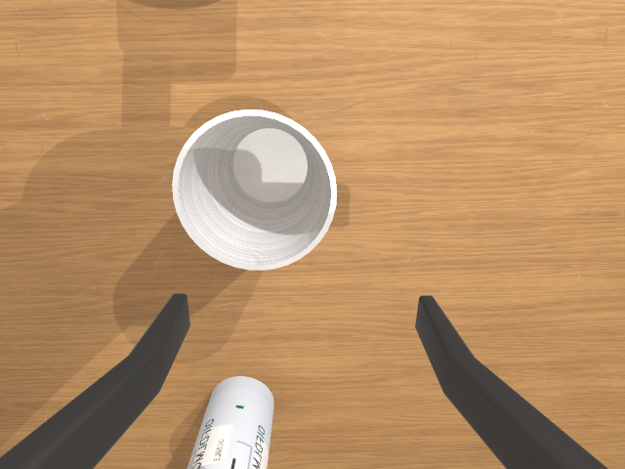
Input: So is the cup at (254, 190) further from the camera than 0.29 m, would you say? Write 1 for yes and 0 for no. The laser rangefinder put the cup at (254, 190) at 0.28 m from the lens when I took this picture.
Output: 0
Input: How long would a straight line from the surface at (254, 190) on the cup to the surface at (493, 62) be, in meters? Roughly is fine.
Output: 0.17 m
